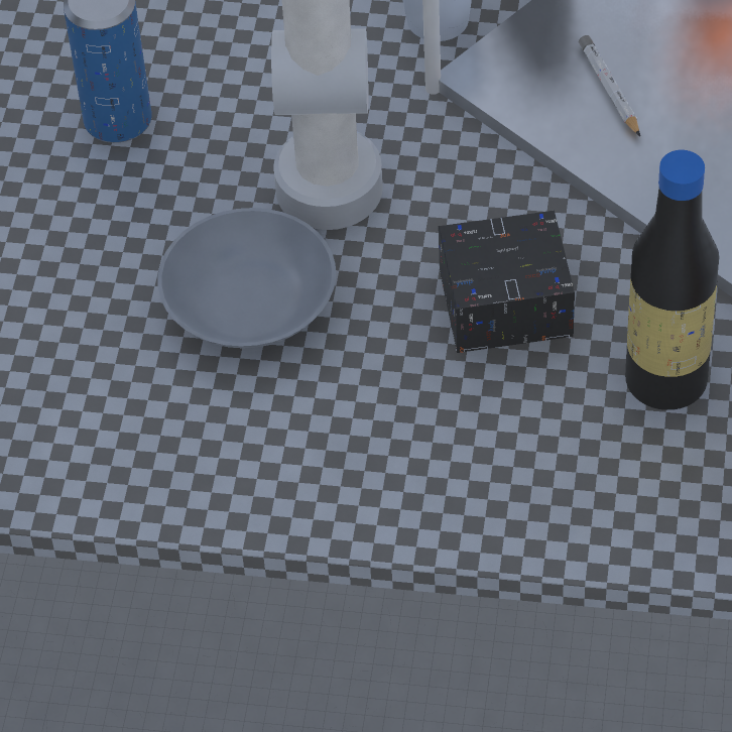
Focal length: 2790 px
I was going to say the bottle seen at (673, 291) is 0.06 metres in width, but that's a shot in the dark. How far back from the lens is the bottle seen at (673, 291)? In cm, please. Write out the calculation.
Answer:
Actual size ≈ 5.9 cm
Edge pixels: (630, 277), (716, 282)
Apparent size = √((716 - 630)² + (282 - 277)²) = 86 px
Depth = focal length · actual size / apparent size = 2790 · 5.9 / 86 = 191.4 cm
